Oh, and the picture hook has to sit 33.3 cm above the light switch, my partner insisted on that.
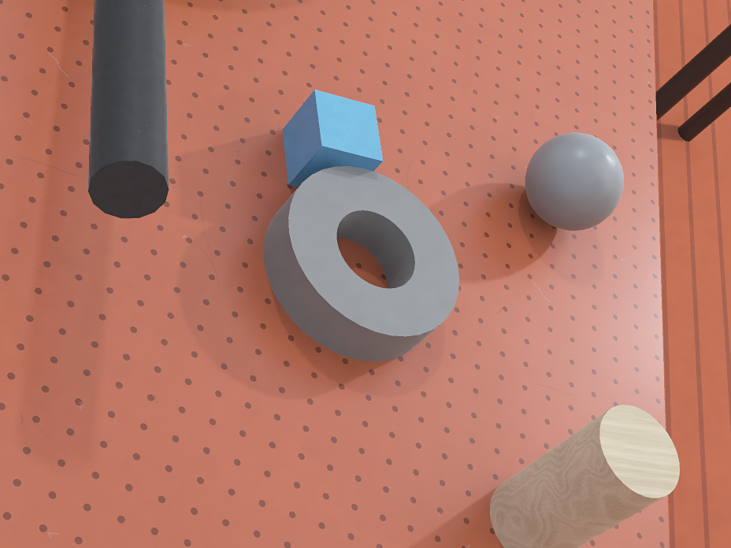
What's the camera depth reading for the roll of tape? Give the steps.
Actual span ≈ 6.7 cm
Edges: (291, 195), (429, 333)
Span in pixels = sqrt((429 - 291)^2 + (333 - 195)^2) = 195 px
Focal length ≈ 1400 px
Depth = focal length * actual span / span in pixels = 1400 * 6.7 / 195 = 48.1 cm
